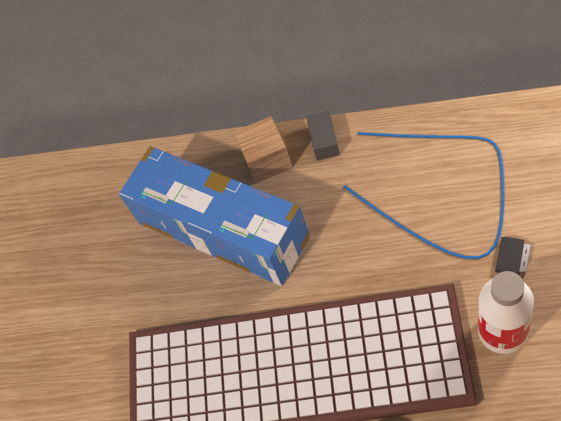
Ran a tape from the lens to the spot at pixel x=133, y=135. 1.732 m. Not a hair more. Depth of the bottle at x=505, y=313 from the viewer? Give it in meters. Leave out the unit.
0.719
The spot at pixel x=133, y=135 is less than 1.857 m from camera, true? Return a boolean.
True
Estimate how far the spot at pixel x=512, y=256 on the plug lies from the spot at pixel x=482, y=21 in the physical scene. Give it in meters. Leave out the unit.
0.992
